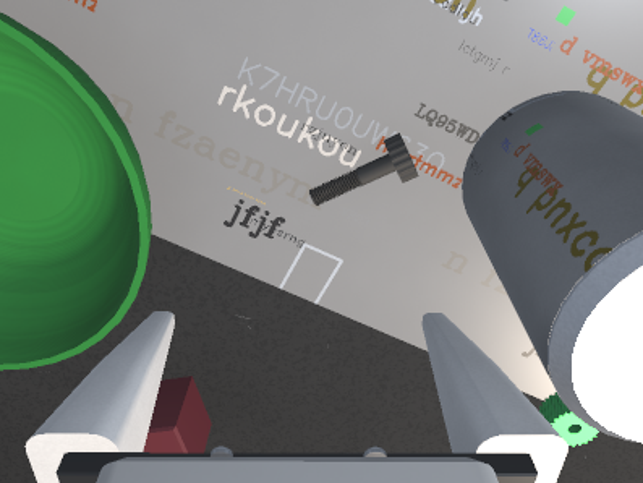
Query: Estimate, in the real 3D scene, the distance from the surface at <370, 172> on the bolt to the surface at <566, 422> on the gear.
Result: About 171 millimeters, straight-line.
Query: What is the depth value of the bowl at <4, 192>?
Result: 232 millimeters from the camera.
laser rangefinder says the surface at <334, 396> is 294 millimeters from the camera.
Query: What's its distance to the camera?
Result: 294 millimeters, as you mentioned.
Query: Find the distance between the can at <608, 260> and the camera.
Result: The camera is 124 millimeters from the can at <608, 260>.
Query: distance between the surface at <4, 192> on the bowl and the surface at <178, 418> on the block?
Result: 134 millimeters
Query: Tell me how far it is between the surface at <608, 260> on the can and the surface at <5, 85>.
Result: Straight line: 221 millimeters.
